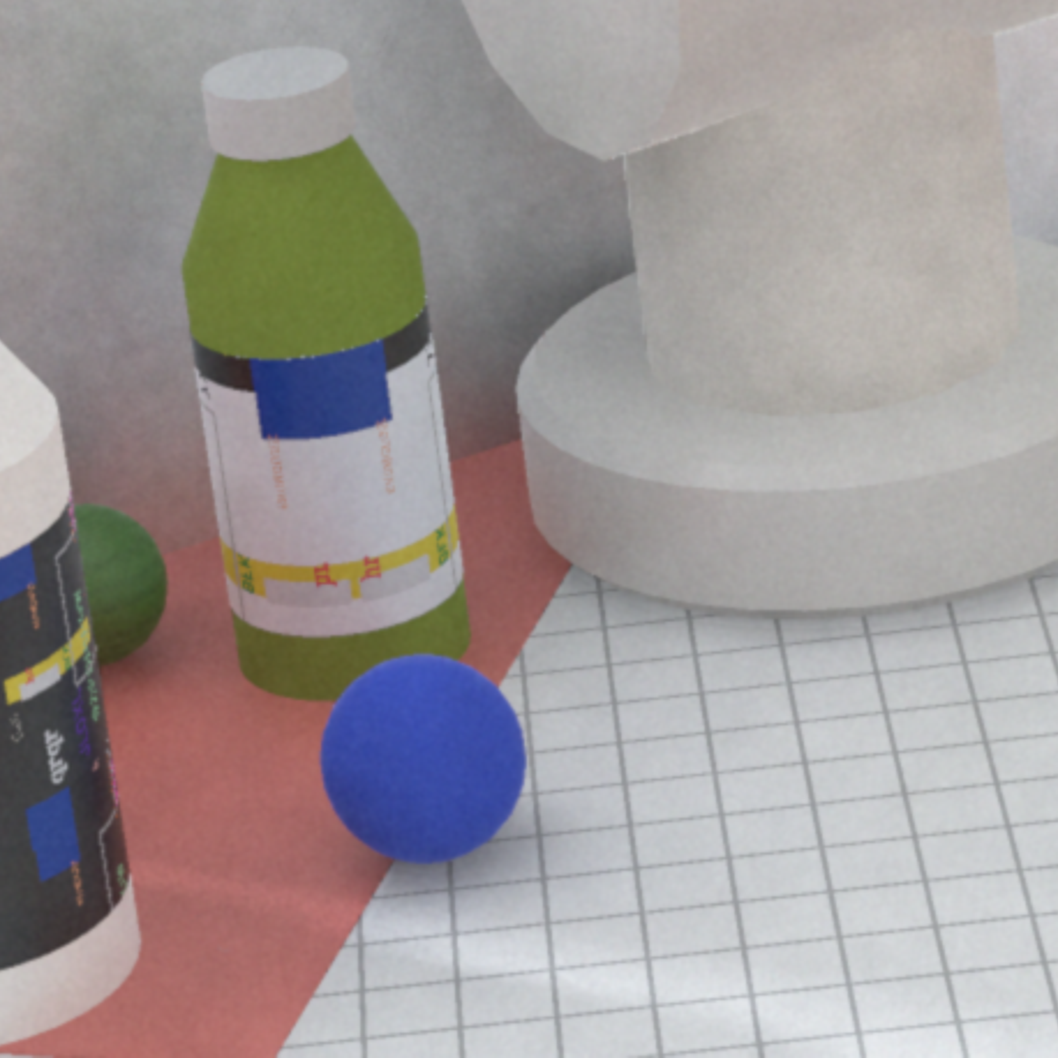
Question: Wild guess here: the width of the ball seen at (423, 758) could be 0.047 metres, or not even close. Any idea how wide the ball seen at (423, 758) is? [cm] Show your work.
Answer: Distance from the camera ~ 108.4 cm
Opposite edges: (322, 760), (525, 760)
Span in pixels = 525 - 322 = 203 px
Focal length ~ 5680 px
Real span = distance from the camera * span in pixels / focal length = 108.4 * 203 / 5680 = 3.9 cm
